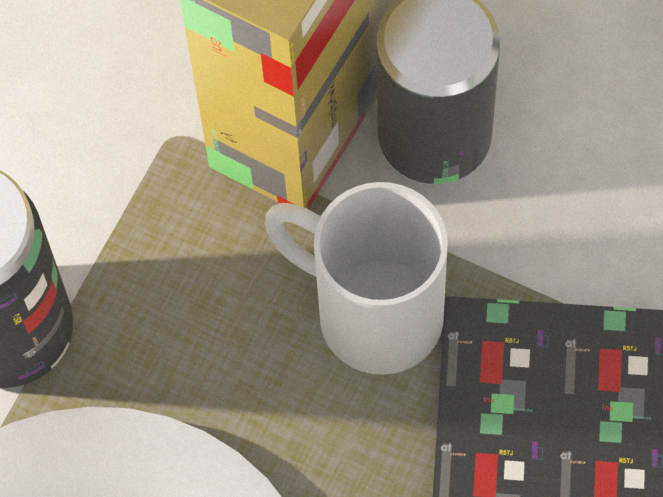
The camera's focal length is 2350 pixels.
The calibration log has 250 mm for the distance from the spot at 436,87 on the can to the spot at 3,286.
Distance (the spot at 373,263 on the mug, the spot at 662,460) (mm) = 197
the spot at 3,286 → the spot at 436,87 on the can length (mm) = 250
